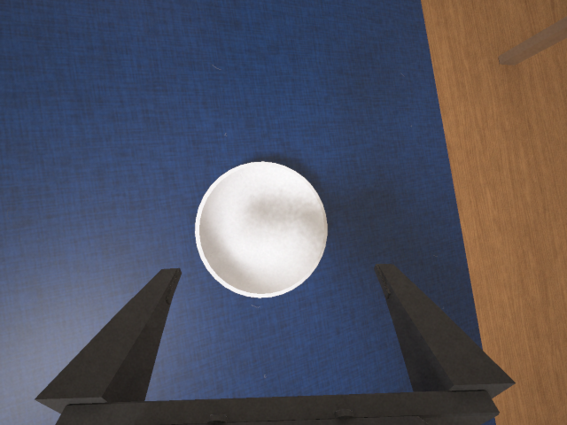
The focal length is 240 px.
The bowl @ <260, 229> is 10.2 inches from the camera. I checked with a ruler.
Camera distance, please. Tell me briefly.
The camera is separated from the bowl @ <260, 229> by 10.2 inches.
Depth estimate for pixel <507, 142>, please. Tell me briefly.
Pixel <507, 142> has a depth from the camera of 74.3 inches.
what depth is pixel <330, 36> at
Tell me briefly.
In camera coordinates, pixel <330, 36> has a depth of 12.2 inches.
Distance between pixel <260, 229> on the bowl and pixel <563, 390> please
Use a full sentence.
Measured in 3D, the distance from pixel <260, 229> on the bowl to pixel <563, 390> is 121.1 inches.
